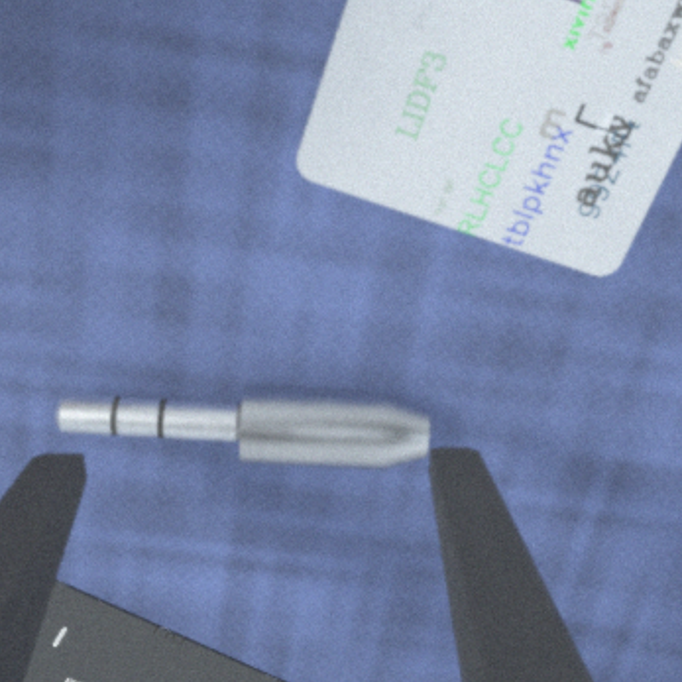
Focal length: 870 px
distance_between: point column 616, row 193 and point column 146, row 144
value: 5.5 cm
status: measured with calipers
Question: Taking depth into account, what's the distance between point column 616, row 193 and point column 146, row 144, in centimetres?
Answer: 5.5 cm

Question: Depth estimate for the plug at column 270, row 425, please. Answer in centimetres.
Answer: about 10.4 cm

